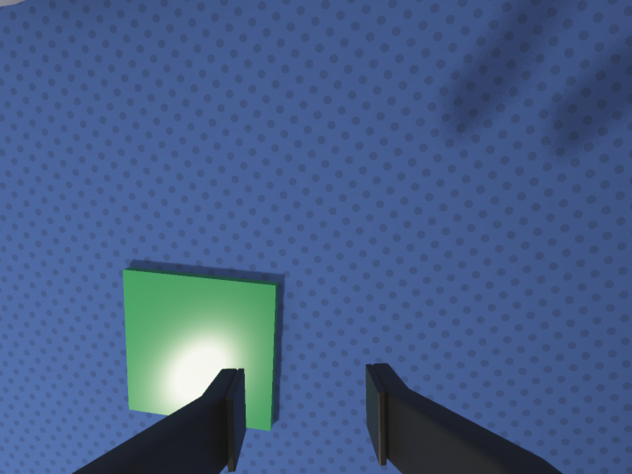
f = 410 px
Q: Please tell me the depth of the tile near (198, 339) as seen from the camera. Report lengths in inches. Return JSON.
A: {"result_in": 10.9}
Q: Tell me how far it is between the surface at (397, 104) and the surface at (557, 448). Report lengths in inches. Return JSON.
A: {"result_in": 9.3}
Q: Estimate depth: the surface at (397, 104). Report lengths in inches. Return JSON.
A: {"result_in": 9.3}
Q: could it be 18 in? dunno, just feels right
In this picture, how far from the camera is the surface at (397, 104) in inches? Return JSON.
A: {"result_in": 9.3}
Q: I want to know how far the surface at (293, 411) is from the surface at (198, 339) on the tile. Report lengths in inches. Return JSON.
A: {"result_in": 3.2}
